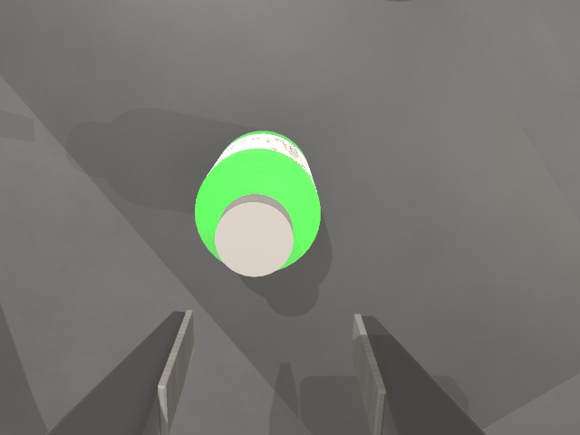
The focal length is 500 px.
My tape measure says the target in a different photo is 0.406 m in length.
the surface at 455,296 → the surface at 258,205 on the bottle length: 0.19 m
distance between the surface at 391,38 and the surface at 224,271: 0.169 m
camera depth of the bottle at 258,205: 0.186 m
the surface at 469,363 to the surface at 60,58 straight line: 0.318 m
